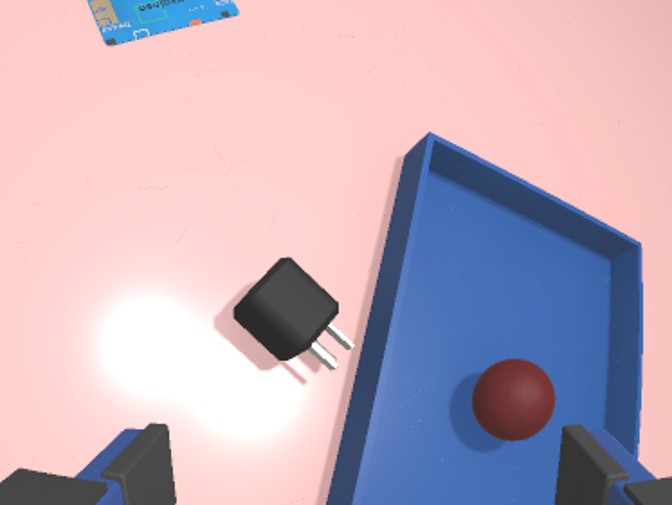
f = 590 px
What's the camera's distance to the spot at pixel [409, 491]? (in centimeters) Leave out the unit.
26.8
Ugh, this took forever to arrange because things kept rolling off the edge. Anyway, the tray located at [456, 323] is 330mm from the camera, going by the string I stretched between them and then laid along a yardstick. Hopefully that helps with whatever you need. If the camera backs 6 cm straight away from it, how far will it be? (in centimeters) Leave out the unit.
39
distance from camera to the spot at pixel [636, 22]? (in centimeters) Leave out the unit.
57
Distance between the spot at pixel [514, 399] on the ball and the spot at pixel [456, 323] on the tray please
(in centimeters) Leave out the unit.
6.4
